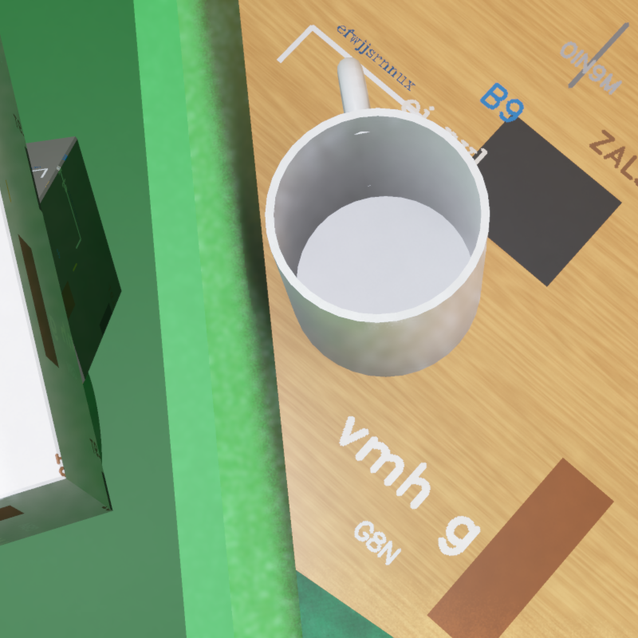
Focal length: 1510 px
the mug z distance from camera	64.5 cm
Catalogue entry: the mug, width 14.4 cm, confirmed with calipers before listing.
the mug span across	14.4 cm
